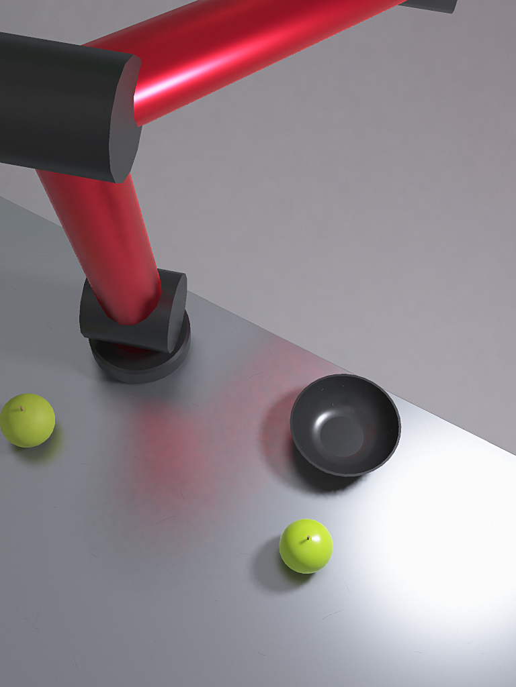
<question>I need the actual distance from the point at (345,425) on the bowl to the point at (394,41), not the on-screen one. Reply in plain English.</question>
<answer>Measured in 3D, the distance from the point at (345,425) on the bowl to the point at (394,41) is 166.3 centimeters.</answer>
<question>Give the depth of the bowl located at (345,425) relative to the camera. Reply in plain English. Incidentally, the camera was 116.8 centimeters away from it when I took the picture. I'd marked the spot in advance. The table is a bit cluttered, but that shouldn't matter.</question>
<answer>Measured from the camera, the bowl located at (345,425) is 116.8 centimeters away.</answer>
